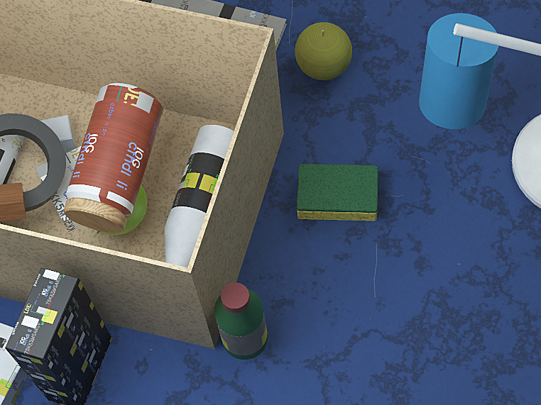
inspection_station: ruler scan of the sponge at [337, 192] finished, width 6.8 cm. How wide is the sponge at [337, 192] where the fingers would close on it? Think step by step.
True size = 6.8 cm (your figure)
Answer: 6.8 cm
